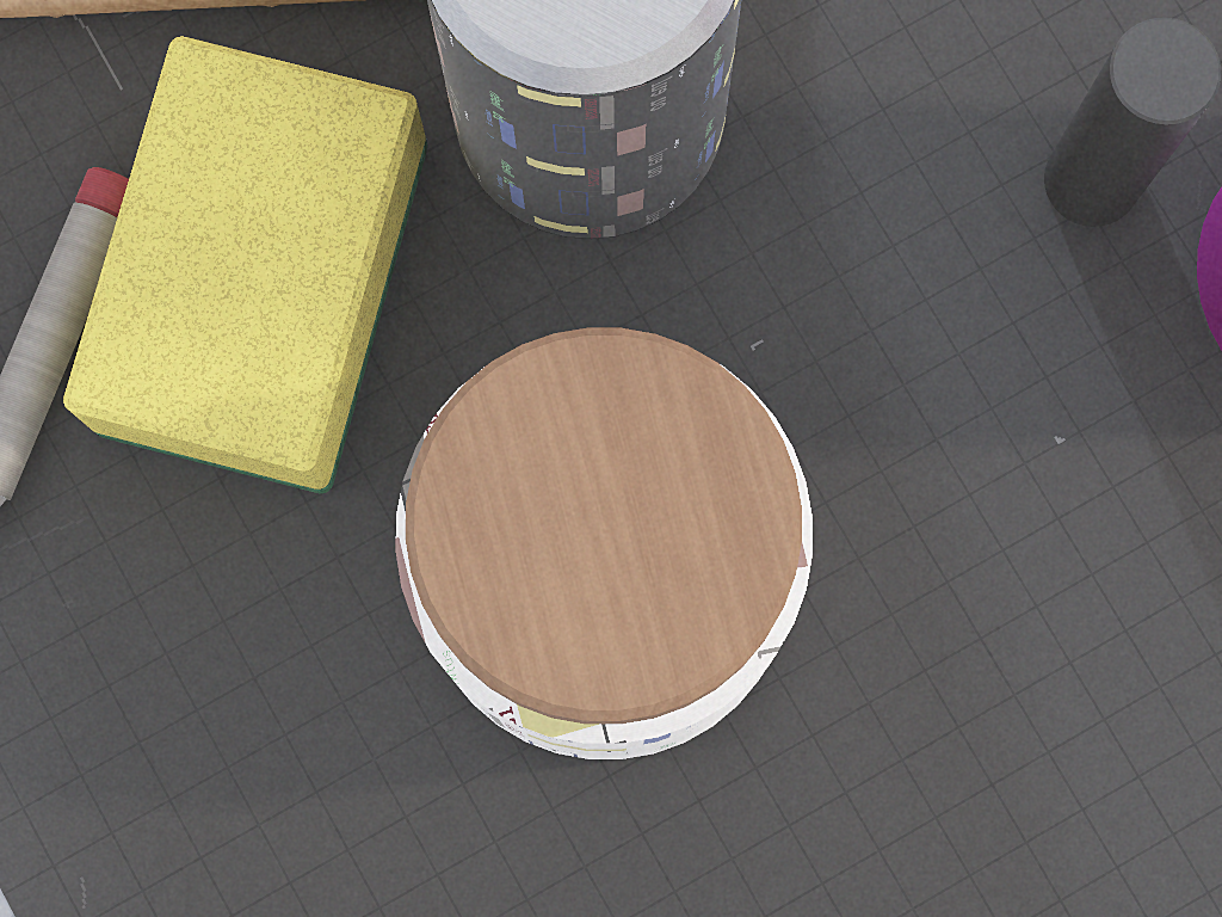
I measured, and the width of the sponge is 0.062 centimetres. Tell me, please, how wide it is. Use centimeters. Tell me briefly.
About 6 centimetres, going by the photo. Is 0.062 centimetres a typo?
